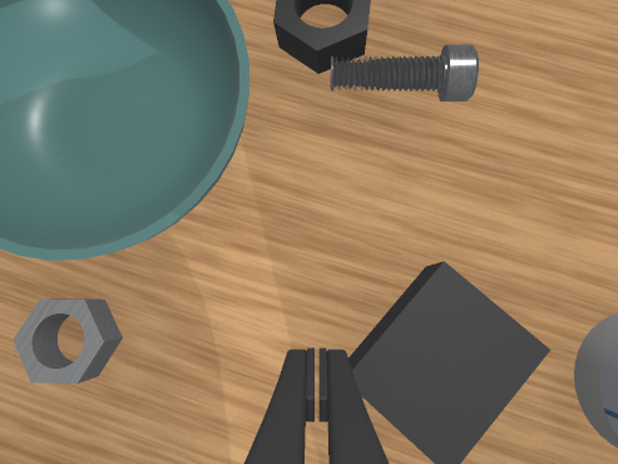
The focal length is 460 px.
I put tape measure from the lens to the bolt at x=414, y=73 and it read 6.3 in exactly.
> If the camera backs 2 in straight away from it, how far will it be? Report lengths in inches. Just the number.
8.3
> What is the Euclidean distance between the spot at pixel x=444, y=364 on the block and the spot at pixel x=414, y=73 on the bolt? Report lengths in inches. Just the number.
3.8
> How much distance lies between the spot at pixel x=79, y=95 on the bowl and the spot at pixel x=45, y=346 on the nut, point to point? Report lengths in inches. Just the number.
3.7
